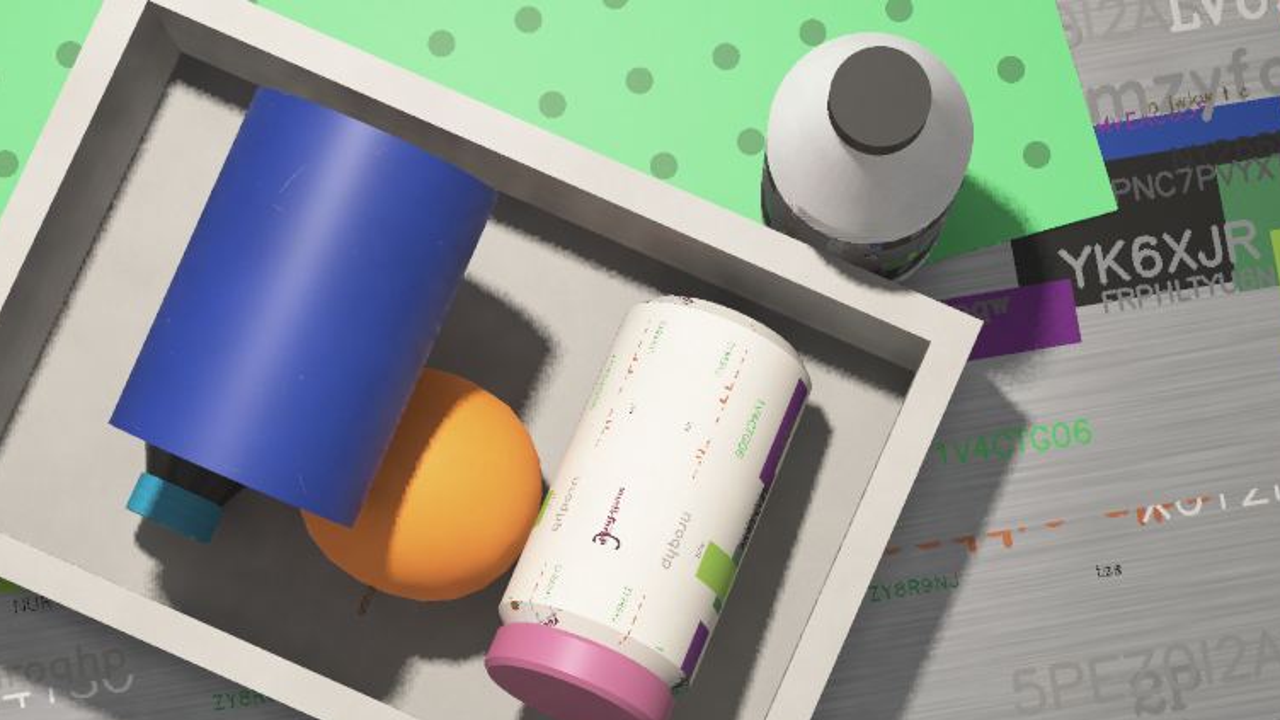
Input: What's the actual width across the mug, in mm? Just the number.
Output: 79
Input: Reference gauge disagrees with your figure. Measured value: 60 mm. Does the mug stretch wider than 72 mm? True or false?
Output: false
